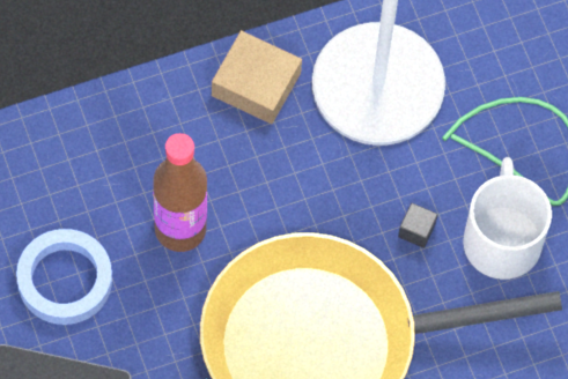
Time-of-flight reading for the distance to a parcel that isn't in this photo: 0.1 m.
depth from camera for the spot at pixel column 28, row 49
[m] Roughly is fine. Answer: 4.3 m
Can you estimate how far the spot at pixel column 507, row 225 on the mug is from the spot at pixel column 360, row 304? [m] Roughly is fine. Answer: 0.2 m
